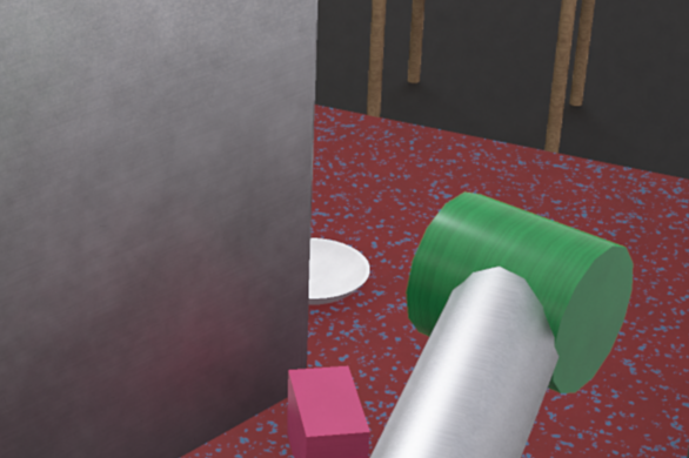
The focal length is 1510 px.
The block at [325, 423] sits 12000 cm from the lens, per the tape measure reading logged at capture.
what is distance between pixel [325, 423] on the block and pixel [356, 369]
Around 17.4 cm.

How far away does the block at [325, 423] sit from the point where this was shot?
Roughly 113.1 cm. The 12000 cm figure must have the wrong number or unit.

